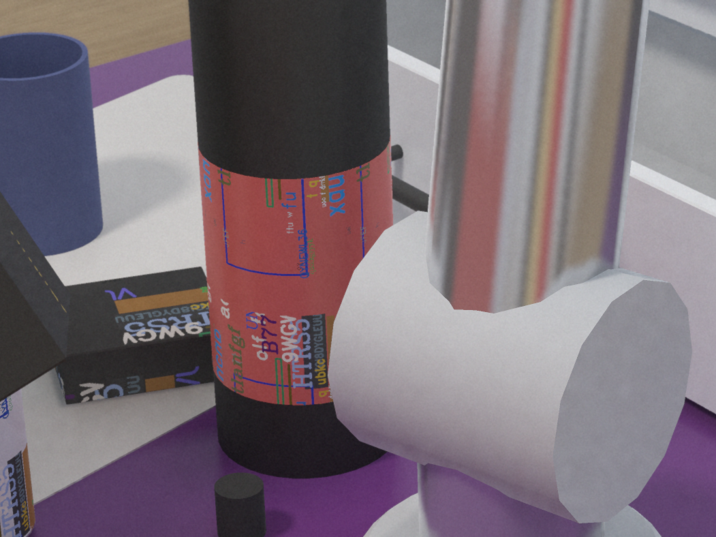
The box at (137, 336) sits 124.6 centimetres from the camera.
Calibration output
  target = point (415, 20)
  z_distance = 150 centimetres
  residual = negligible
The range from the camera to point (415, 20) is 150 centimetres.
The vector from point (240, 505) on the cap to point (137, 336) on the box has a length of 15.3 centimetres.
